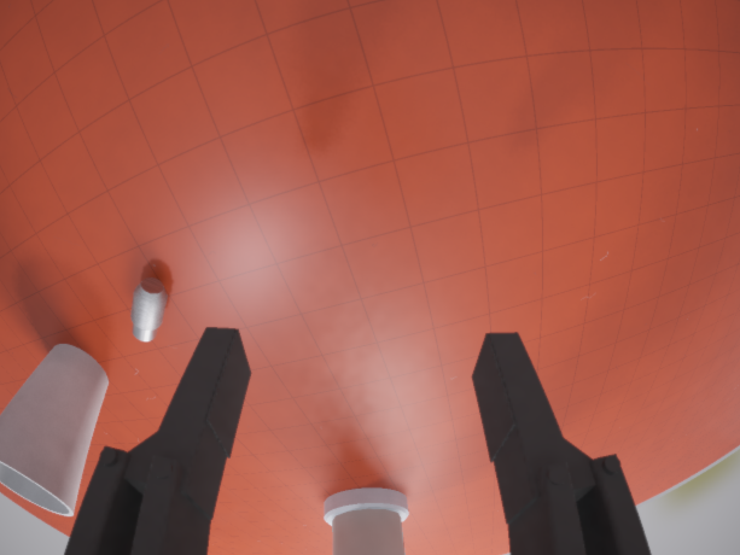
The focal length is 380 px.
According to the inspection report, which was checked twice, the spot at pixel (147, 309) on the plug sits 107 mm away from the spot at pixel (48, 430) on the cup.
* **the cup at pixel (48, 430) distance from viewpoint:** 152 mm
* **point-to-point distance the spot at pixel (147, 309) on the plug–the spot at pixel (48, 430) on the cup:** 107 mm
